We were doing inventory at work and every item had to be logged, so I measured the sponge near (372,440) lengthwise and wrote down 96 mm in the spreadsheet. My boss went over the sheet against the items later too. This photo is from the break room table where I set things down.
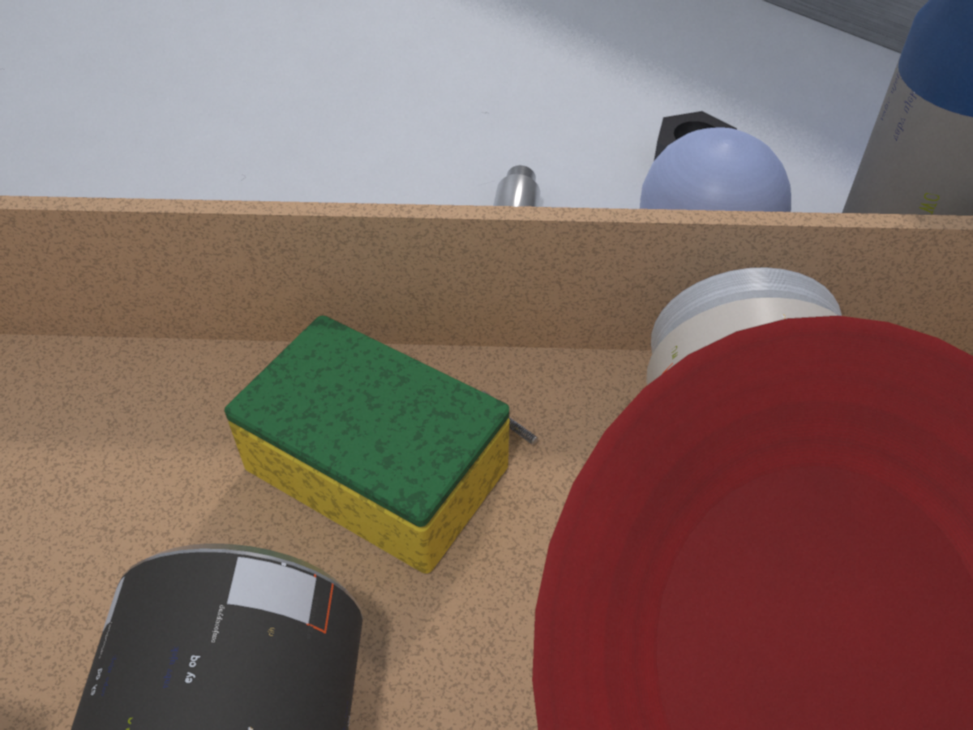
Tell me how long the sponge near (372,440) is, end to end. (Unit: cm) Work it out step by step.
True size = 9.6 cm (from the question)
There's nothing to calculate: the length is 9.6 cm.
